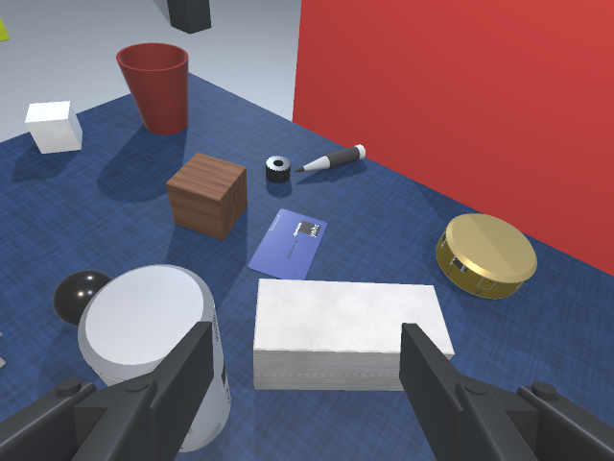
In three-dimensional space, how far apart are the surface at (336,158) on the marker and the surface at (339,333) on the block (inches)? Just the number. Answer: 10.2
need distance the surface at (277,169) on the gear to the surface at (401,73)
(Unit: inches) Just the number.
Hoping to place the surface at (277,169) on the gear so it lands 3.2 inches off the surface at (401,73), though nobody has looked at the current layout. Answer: 17.7
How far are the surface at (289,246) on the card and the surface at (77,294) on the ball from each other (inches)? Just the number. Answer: 7
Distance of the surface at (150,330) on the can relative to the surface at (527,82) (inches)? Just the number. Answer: 27
